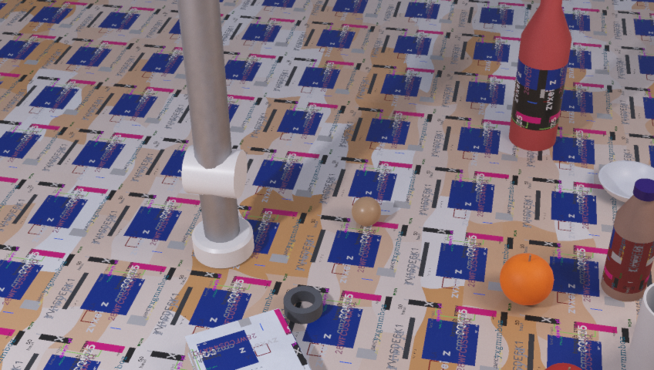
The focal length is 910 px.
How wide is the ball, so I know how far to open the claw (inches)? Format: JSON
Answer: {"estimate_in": 1.6}
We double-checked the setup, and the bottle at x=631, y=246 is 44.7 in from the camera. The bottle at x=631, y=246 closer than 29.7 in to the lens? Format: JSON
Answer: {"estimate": false}
